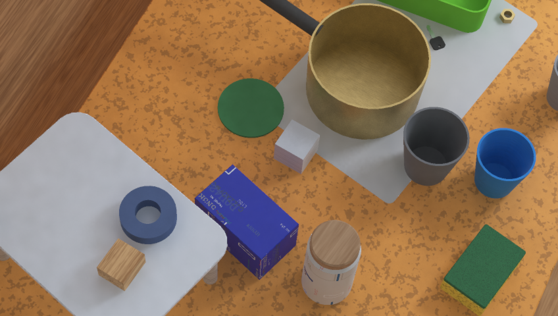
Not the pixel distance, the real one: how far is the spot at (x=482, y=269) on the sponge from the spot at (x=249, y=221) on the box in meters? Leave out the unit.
0.32
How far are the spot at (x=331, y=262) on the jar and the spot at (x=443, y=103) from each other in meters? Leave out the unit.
0.38
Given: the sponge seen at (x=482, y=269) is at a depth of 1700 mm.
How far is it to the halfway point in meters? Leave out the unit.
0.85
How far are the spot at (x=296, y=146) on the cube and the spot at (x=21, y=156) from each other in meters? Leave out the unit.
0.39
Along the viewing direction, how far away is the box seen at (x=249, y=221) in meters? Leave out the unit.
1.67
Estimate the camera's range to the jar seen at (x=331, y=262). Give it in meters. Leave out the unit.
1.58
